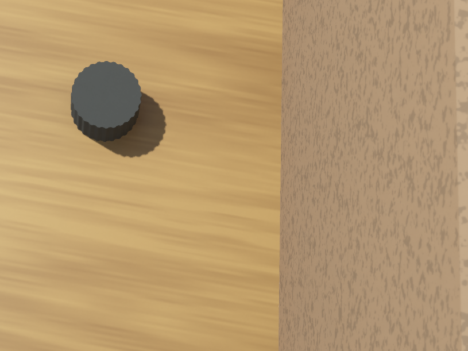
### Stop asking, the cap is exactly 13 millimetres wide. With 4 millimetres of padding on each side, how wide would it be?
21 millimetres

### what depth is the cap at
282 millimetres

